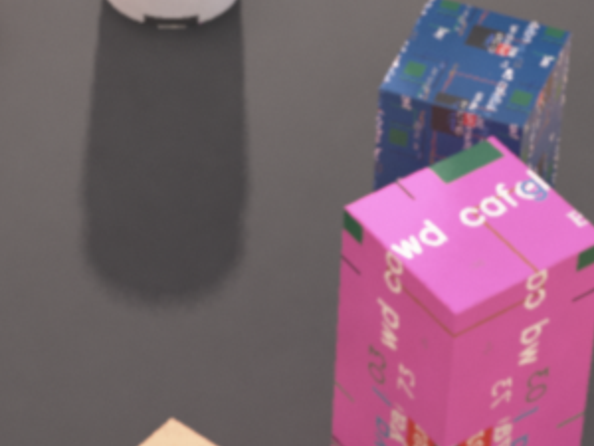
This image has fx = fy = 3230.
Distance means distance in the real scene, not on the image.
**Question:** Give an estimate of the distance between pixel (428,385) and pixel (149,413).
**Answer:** Approx. 0.22 meters

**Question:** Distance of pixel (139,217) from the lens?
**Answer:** Approx. 1.65 meters

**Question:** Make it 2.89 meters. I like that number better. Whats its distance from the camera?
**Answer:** Approx. 1.65 meters

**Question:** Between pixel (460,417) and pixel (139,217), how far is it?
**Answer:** Approx. 0.32 meters

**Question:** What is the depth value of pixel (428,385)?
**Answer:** Approx. 1.38 meters

